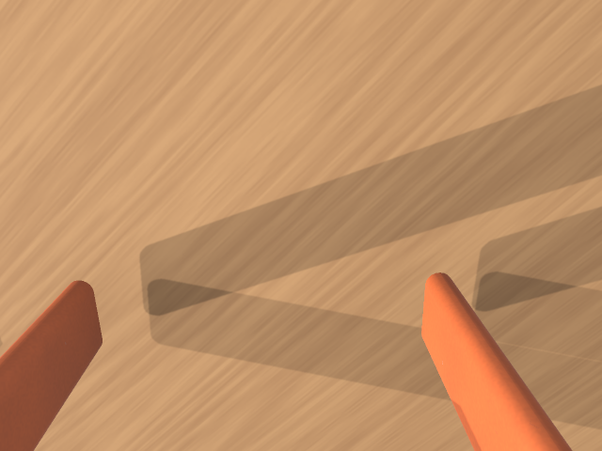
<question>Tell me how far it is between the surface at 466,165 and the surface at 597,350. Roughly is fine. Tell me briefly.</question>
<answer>Approximately 3 inches.</answer>
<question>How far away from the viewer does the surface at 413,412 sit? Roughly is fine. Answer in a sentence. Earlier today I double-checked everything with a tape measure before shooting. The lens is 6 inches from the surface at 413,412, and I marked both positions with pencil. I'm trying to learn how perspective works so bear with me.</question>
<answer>The depth is 6 inches.</answer>
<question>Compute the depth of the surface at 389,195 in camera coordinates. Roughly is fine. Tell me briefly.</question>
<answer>Depth: 5 inches.</answer>
